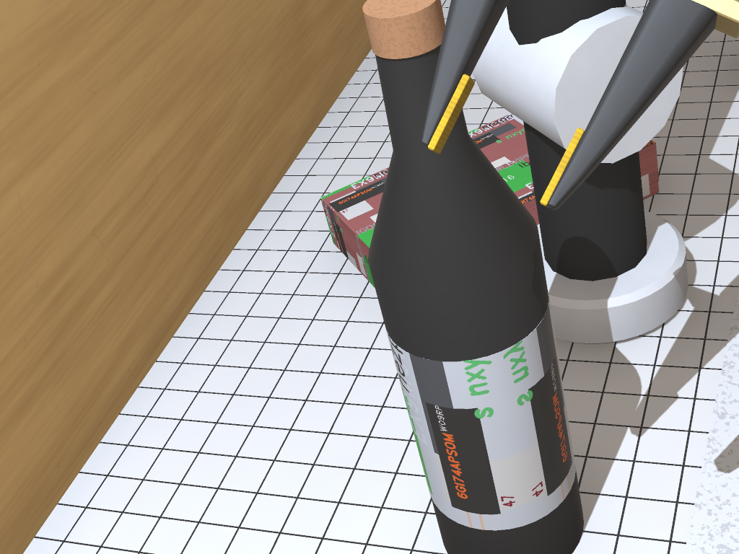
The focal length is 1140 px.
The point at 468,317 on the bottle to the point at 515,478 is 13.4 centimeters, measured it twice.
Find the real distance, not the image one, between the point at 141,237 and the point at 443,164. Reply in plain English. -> It comes to 48.7 centimeters.
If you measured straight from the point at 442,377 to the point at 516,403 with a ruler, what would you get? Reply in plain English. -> It comes to 5 centimeters.
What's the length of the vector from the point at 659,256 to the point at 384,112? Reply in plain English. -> It comes to 50.2 centimeters.
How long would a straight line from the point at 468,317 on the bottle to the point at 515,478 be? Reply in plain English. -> 13.4 centimeters
